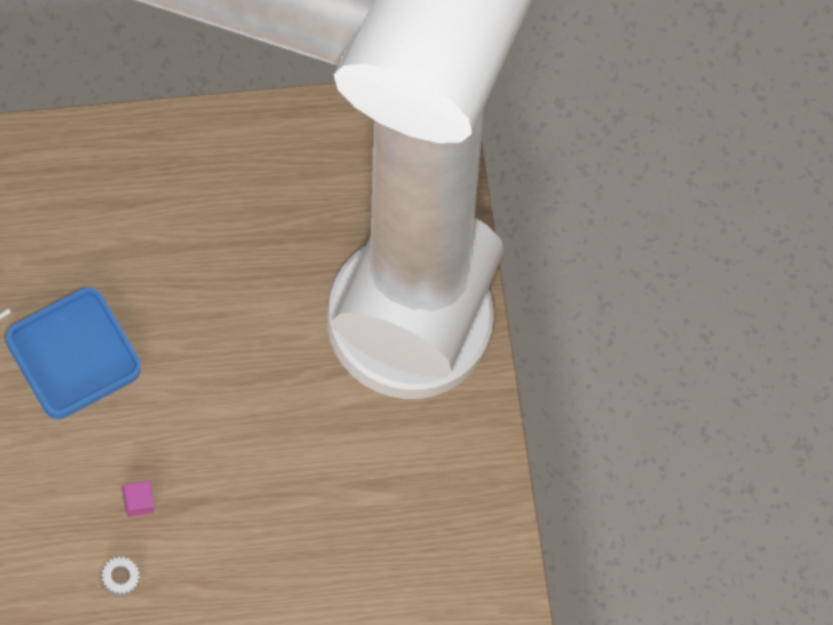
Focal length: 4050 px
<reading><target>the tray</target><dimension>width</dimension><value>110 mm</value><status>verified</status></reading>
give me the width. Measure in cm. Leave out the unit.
11
